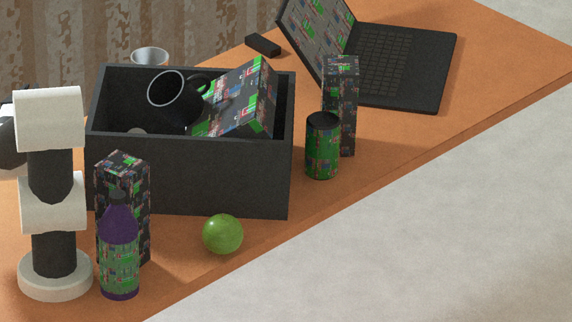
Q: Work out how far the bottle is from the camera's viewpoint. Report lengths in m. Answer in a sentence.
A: The distance from the camera to the bottle is 3.24 m.
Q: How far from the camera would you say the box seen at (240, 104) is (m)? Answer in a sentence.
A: The range from the camera to the box seen at (240, 104) is 3.48 m.
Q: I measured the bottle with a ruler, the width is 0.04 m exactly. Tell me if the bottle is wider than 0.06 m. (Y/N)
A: N
